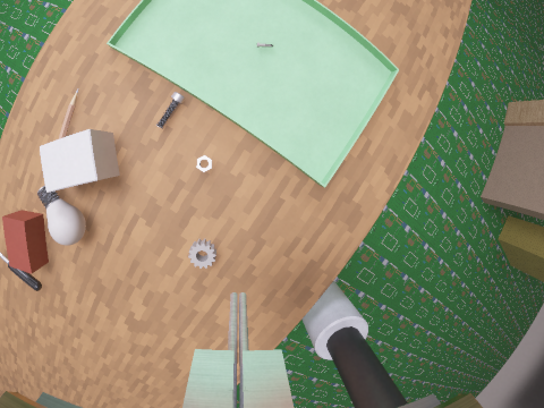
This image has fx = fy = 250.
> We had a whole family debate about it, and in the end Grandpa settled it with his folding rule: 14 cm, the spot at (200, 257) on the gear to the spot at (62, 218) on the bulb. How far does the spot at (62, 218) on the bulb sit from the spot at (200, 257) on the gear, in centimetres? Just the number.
14
